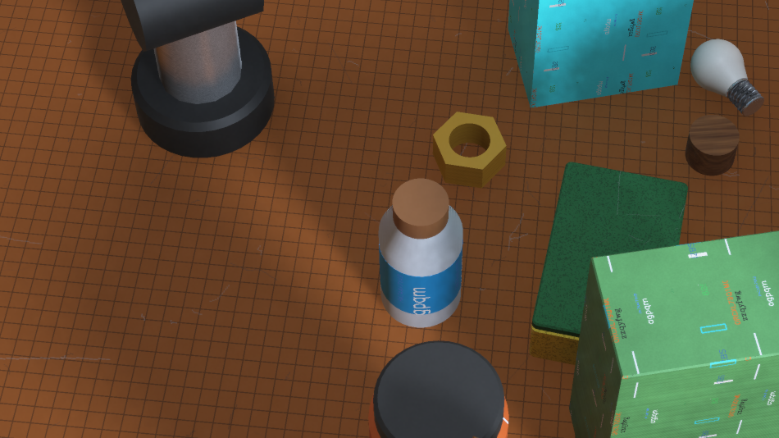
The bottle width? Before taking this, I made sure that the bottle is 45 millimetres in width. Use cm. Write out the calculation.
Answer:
True size: about 4.5 cm, as given
Answer: 4.5 cm
